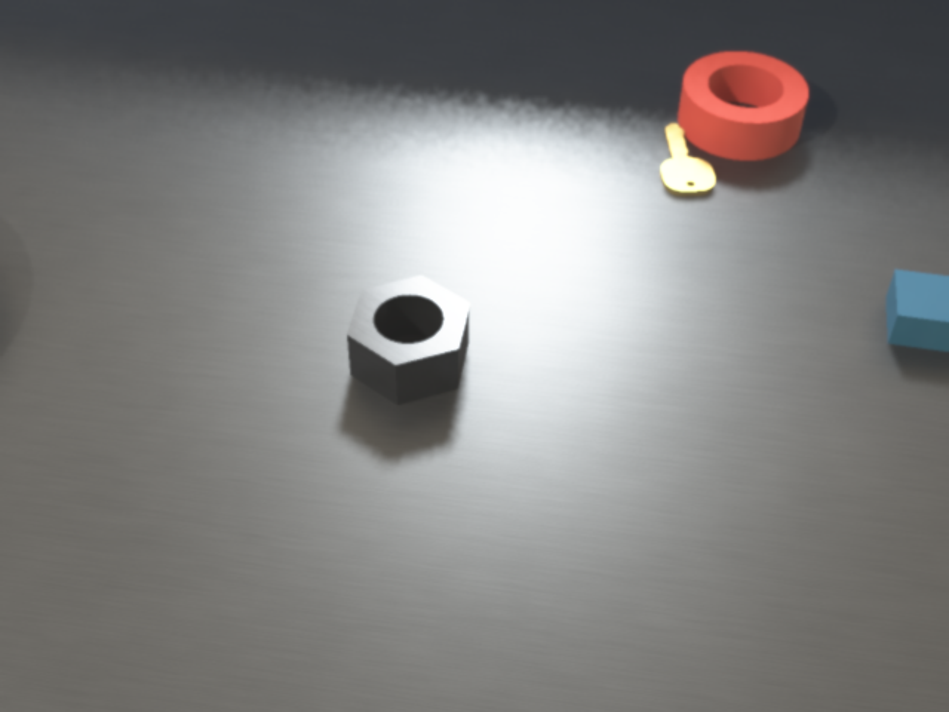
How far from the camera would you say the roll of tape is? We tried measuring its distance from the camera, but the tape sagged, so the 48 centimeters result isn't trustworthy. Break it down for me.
Physical span ≈ 5.0 cm
Endpoints: (681, 95), (802, 115)
Apparent span = √((802 - 681)² + (115 - 95)²) = 123 px
Focal length ≈ 1290 px
Depth = focal length × physical span / apparent span = 1290 × 5.0 / 123 = 52.4 cm
